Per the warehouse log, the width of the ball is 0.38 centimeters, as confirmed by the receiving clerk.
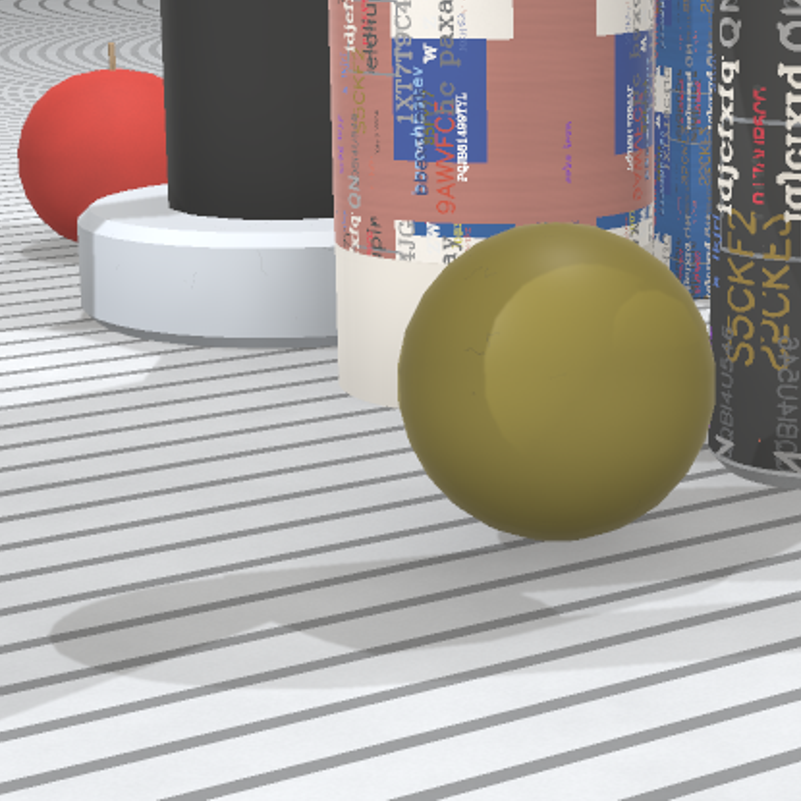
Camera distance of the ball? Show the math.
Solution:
0.38 centimeters can't be right, so I'll go by the picture.
Actual size ≈ 6.5 cm
Endpoints: (443, 494), (669, 268)
Size in the image = √((669 − 443)² + (494 − 268)²) = 320 px
Focal length ≈ 2180 px
Distance = focal length × actual size / size in the image = 2180 × 6.5 / 320 = 44.3 cm
